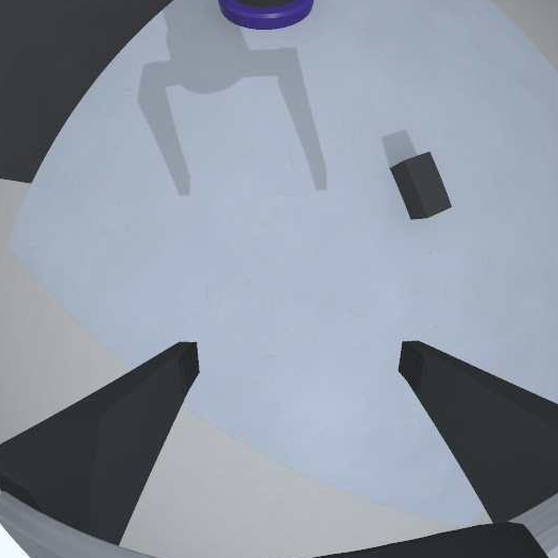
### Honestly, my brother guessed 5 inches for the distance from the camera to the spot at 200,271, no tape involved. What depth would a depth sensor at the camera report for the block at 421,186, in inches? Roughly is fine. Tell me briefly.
About 7 inches.

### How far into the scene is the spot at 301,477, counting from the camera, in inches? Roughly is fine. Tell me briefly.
Its depth is about 39 inches.

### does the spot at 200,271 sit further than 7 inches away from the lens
Yes.

